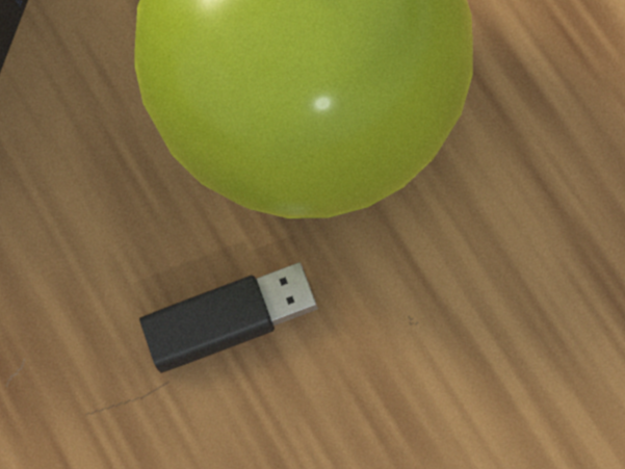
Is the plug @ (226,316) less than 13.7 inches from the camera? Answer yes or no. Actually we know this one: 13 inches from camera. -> Yes.
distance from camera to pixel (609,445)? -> 12.6 inches.
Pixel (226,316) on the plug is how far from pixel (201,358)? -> 0.5 inches.
